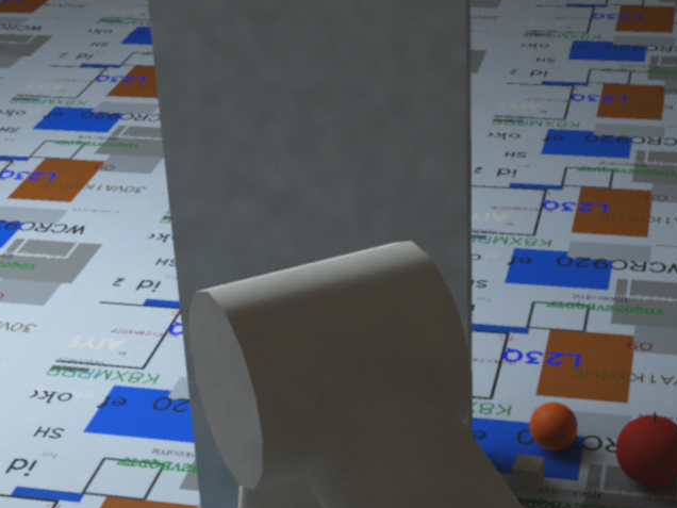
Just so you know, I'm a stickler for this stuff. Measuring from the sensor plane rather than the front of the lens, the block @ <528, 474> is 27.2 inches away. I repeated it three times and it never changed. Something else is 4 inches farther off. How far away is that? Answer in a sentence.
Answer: Going by the figure you gave, it's 31.2 inches.
